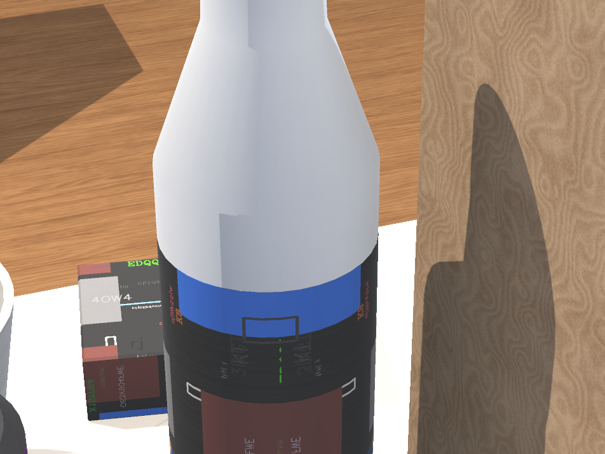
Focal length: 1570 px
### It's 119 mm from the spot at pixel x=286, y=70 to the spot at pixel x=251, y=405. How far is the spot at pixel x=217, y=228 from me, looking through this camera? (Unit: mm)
Approximately 494 mm

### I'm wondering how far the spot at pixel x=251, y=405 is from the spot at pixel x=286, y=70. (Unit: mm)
119 mm

